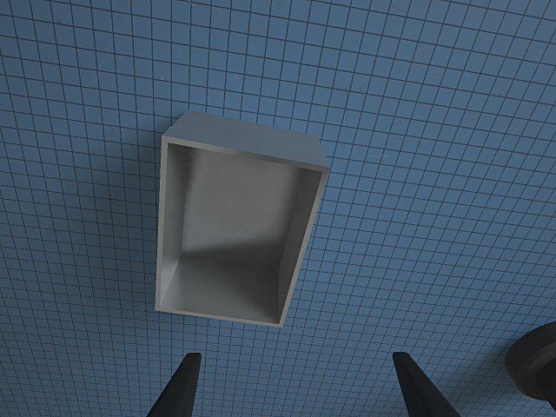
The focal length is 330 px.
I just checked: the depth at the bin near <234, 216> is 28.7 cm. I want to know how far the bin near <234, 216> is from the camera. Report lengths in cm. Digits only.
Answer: 28.7
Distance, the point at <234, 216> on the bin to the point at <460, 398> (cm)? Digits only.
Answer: 37.7
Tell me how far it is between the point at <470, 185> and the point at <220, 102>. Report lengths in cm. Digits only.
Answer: 21.5
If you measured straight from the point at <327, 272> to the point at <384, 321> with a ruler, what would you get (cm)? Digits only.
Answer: 9.2
